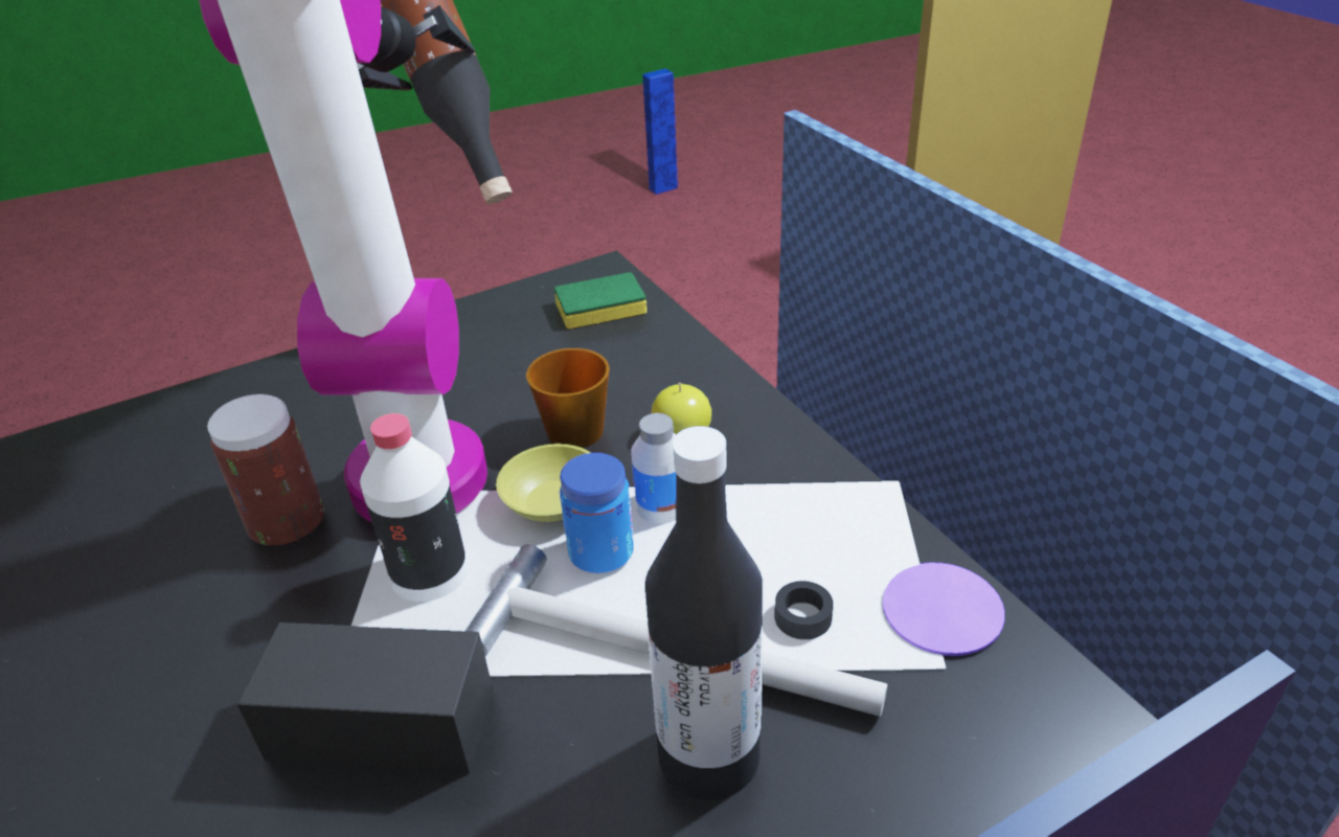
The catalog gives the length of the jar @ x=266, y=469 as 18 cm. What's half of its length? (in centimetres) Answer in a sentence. Going by the figure you gave, it's 9 centimetres.
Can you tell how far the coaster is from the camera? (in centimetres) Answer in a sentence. That's 107.5 centimetres.
